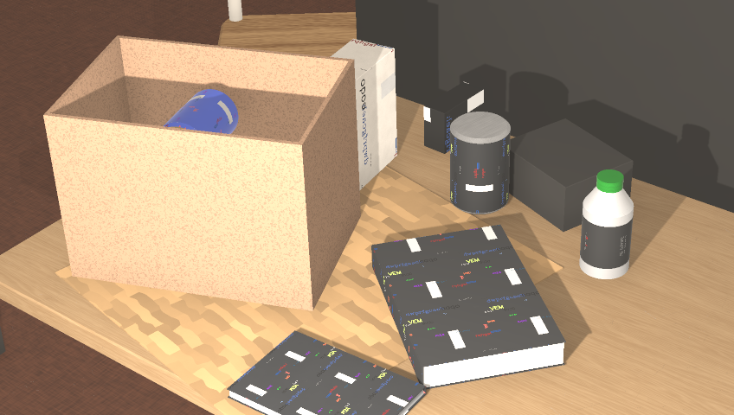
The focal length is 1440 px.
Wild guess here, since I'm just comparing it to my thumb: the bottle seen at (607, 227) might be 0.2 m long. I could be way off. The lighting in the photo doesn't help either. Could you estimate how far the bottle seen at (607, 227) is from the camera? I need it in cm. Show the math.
Real size ≈ 13.1 cm
Endpoints: (603, 279), (610, 169)
Apparent size = √((610 − 603)² + (279 − 169)²) = 110 px
Depth = focal length × real size / apparent size = 1440 × 13.1 / 110 = 171.5 cm
